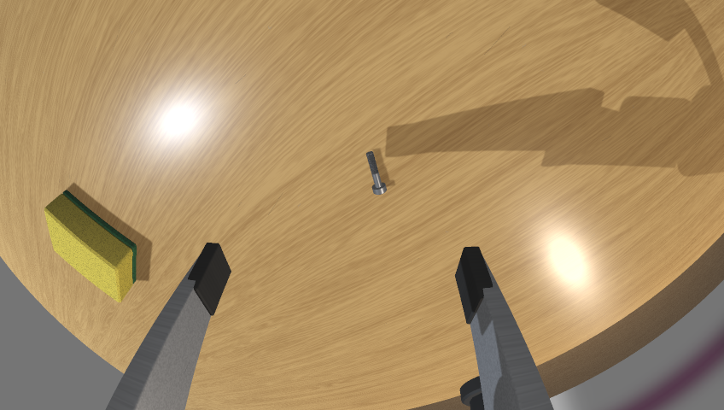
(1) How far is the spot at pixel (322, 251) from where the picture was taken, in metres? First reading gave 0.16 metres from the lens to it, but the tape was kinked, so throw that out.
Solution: 0.19 metres.
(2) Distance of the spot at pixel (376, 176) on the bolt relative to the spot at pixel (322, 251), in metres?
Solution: 0.07 metres.
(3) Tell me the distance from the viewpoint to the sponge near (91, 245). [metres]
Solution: 0.17 metres.
